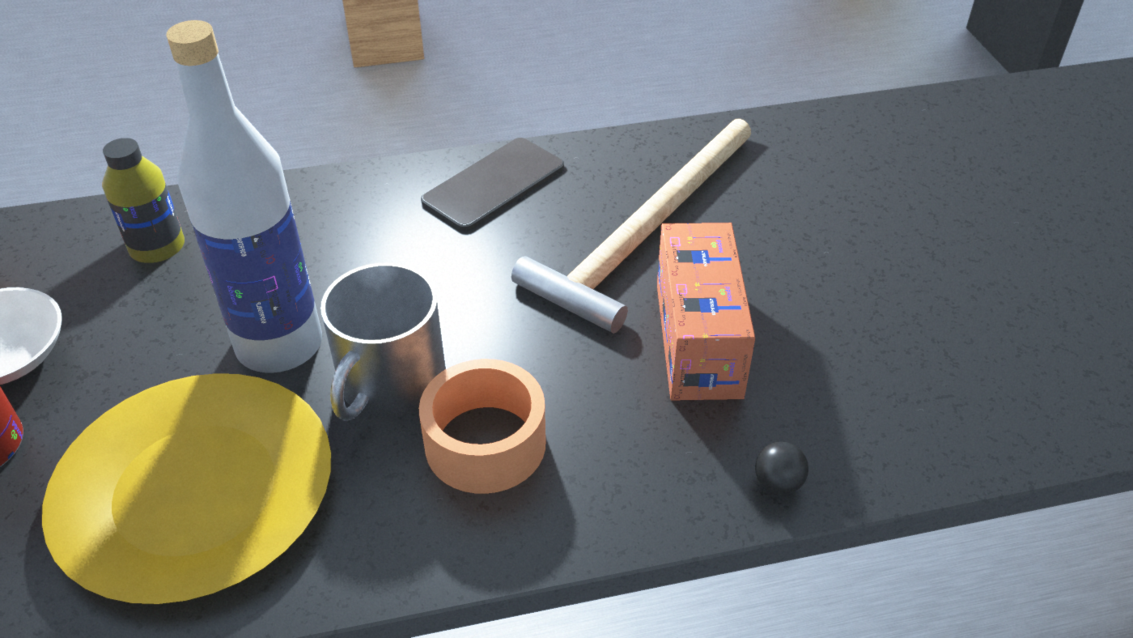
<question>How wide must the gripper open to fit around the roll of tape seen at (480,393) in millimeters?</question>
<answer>around 93mm</answer>
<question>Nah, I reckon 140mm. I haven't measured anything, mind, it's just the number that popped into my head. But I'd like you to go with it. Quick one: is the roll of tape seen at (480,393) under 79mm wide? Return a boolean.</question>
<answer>false</answer>
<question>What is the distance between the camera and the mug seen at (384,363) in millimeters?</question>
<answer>around 807mm</answer>
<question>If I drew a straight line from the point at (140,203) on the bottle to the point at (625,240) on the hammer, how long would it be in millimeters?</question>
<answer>around 441mm</answer>
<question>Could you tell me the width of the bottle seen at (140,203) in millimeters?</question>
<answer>around 51mm</answer>
